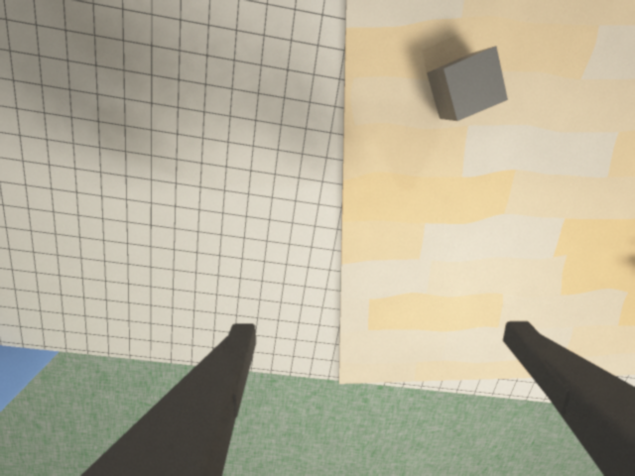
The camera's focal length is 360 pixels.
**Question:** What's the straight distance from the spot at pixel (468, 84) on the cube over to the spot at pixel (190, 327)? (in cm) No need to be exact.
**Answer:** 21 cm.

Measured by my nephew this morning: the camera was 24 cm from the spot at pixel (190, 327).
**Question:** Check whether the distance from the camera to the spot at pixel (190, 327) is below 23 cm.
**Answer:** Nope.

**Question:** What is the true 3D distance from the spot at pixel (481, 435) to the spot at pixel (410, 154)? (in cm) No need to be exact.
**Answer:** 158 cm.

